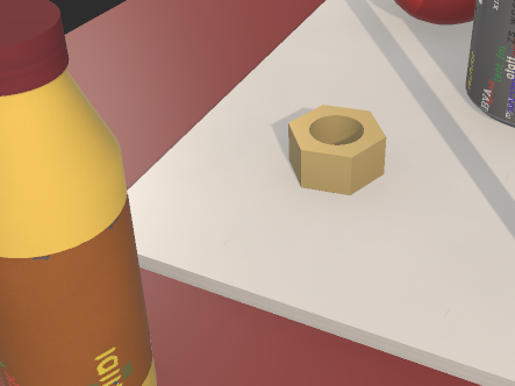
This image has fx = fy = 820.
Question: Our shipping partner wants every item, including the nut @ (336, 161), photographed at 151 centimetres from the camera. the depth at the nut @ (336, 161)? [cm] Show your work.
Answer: True size ≈ 4.3 cm
Edges: (288, 149), (385, 149)
Apparent size = 385 - 288 = 97 px
Distance = focal length · true size / apparent size = 820 · 4.3 / 97 = 36.4 cm
